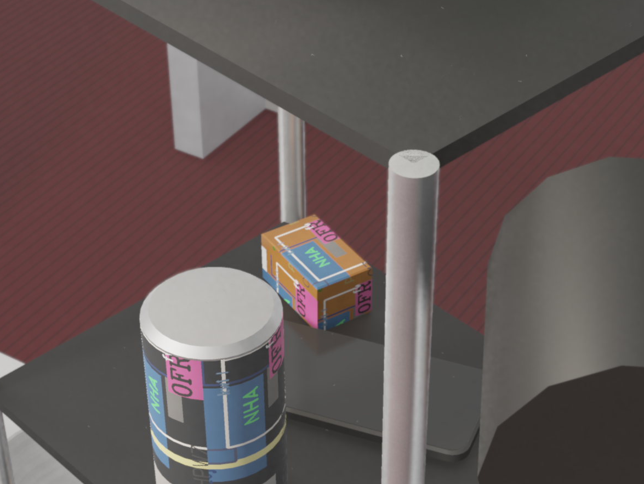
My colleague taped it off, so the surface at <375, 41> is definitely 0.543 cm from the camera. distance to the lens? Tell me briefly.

0.543 cm can't be right. It looks like about 0.543 m.

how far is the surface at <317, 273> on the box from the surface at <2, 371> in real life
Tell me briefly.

I get 0.533 m.

